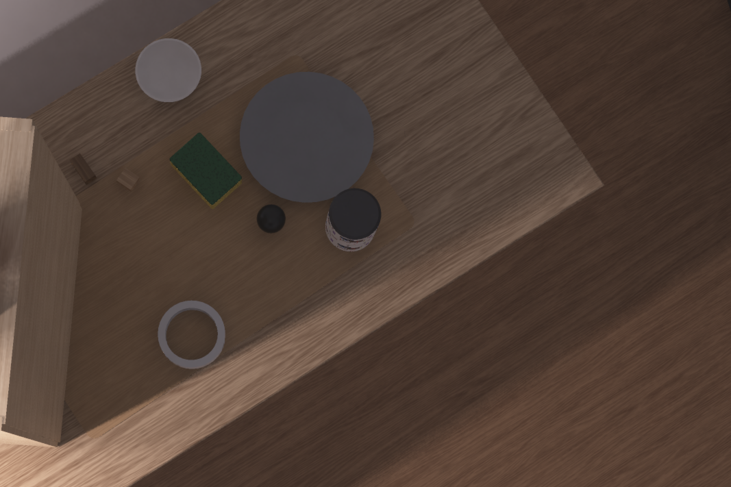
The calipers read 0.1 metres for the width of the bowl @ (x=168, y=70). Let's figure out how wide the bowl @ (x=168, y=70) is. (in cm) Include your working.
True span = 10.0 cm (from the question)
Answer: 10.0 cm
